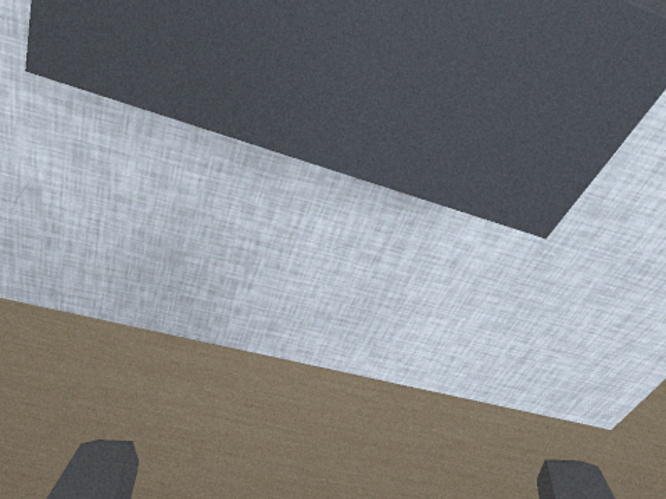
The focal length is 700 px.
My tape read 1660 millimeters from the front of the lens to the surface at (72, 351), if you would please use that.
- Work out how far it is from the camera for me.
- 1660 millimeters.
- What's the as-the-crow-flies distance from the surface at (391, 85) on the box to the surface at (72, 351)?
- Around 1624 millimeters.
